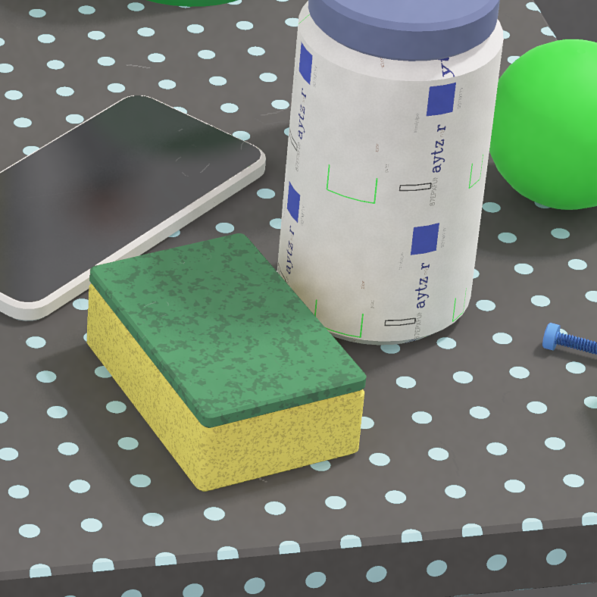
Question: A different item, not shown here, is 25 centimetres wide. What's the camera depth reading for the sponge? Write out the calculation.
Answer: True size ≈ 6.9 cm
Opposite edges: (145, 419), (301, 301)
Size in pixels = √((301 − 145)² + (419 − 301)²) = 196 px
Focal length ≈ 3280 px
Distance = focal length × true size / size in pixels = 3280 × 6.9 / 196 = 115.5 cm
